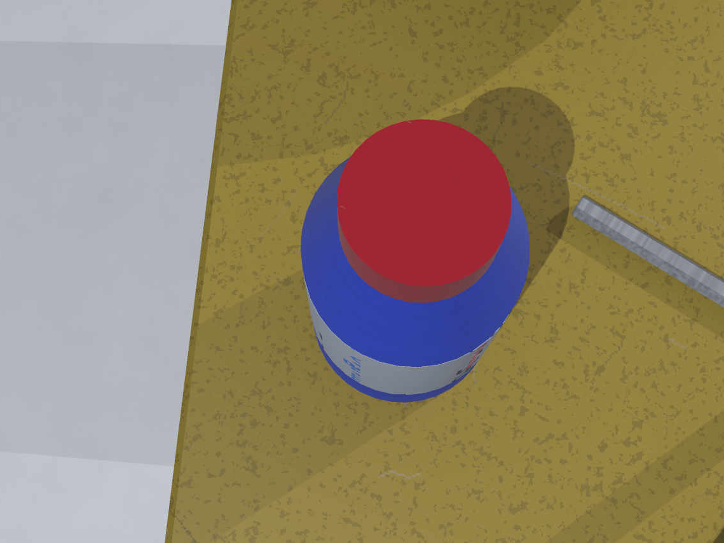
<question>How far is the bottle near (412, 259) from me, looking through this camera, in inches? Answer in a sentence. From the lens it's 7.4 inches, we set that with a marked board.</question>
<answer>Seen from the camera, the bottle near (412, 259) lies at a depth of 7.4 inches.</answer>
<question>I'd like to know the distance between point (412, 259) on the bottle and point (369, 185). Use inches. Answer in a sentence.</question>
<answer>From point (412, 259) on the bottle to point (369, 185) it is 0.6 inches.</answer>
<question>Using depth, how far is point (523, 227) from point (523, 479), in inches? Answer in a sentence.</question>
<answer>Measured in 3D, the distance from point (523, 227) to point (523, 479) is 3.2 inches.</answer>
